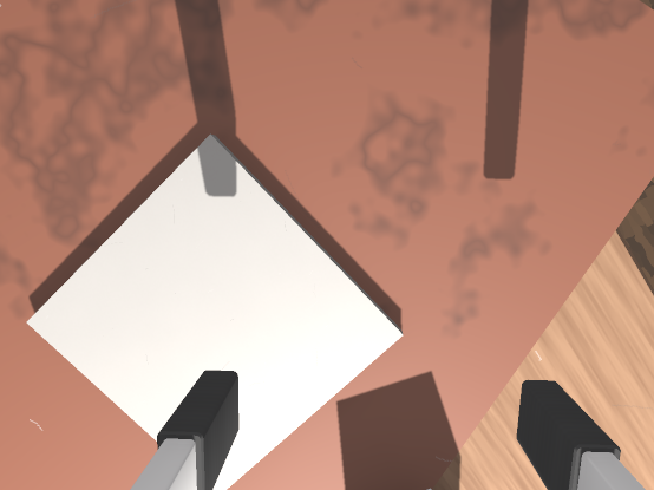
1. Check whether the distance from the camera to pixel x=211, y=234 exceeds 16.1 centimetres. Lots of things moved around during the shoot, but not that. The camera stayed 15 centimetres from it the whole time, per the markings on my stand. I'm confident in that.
No
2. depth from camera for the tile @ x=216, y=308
About 15.4 centimetres
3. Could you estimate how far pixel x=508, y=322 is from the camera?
About 15.4 centimetres
